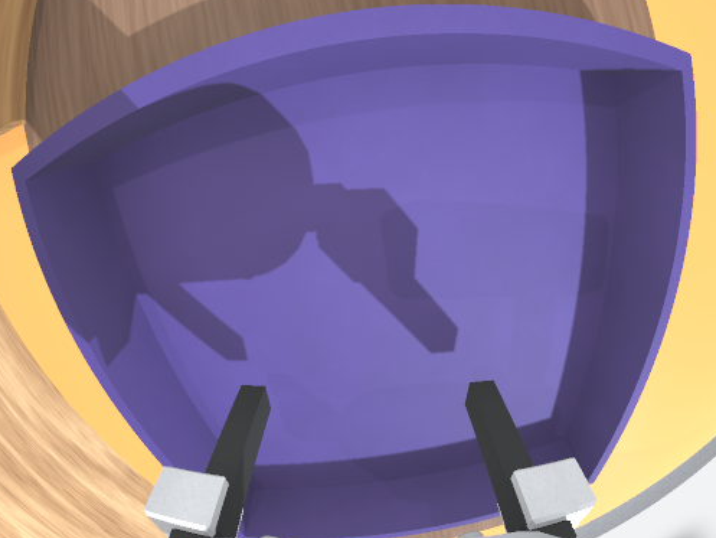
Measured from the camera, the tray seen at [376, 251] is 10.1cm away.
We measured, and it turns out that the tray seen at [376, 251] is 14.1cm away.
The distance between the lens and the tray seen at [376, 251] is 14.1cm.
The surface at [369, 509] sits 18.8cm from the camera.
